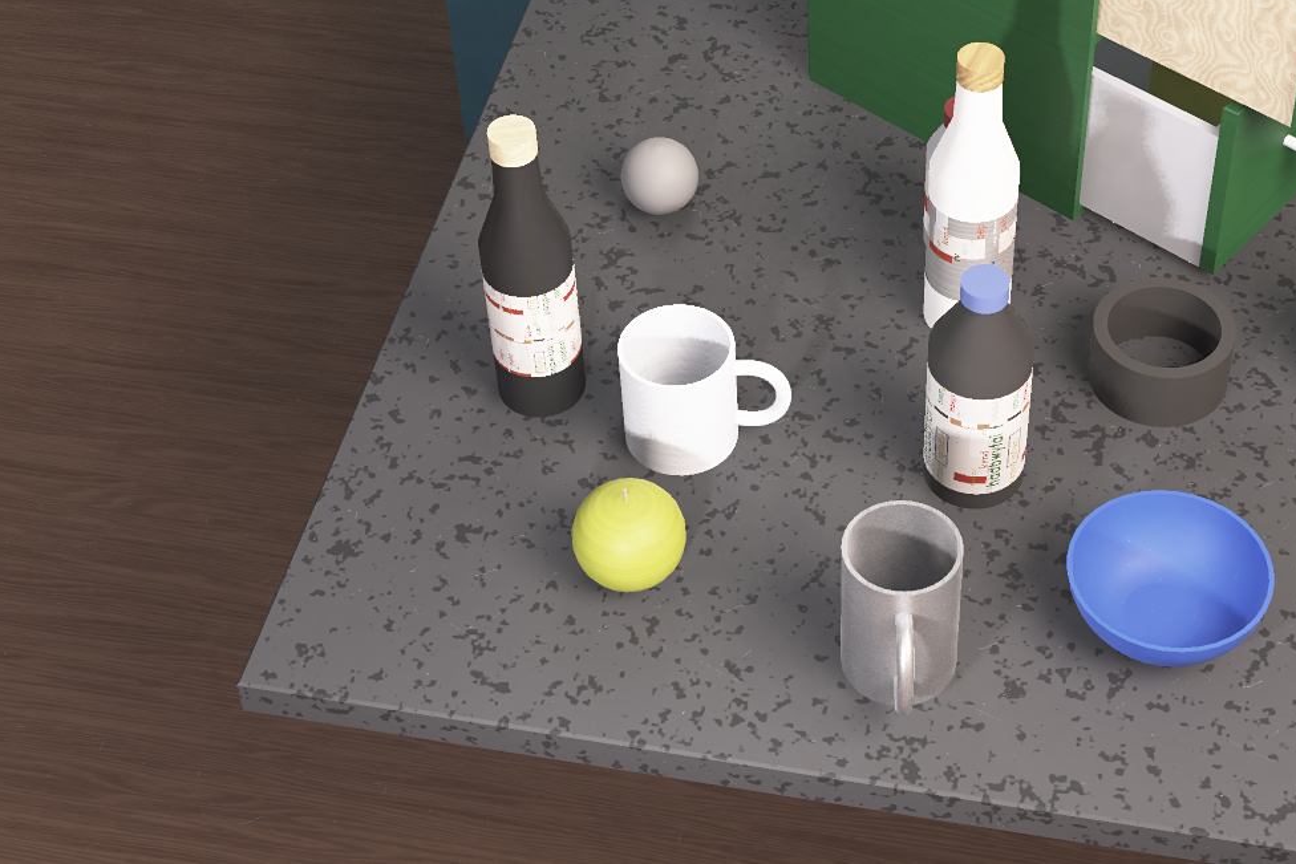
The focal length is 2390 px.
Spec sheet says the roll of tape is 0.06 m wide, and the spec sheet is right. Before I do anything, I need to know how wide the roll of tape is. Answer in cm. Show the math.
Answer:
Actual size ≈ 6.0 cm (from the question)
So the width is 6.0 cm.
